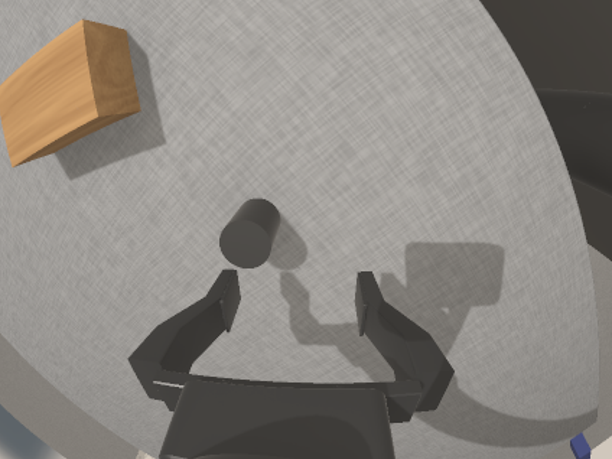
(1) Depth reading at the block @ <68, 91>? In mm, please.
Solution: Approximately 119 millimetres
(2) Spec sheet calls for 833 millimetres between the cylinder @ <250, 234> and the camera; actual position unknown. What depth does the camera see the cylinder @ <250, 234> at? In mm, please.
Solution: Approximately 152 millimetres
